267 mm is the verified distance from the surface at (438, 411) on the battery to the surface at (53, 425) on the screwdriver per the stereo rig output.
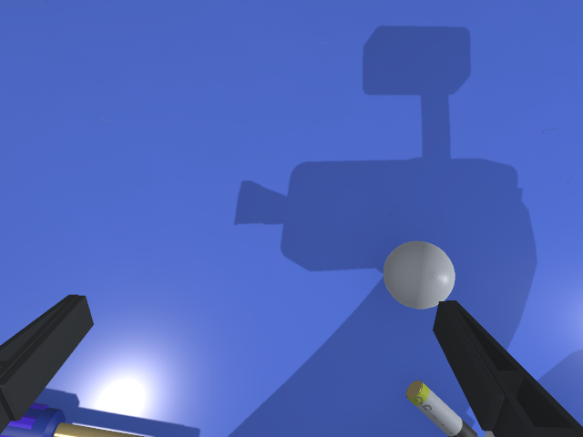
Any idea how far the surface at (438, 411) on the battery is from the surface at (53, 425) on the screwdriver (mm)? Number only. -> 267
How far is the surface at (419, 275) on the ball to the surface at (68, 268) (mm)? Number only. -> 252
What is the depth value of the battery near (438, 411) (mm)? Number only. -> 263
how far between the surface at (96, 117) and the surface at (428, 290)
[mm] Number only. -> 279
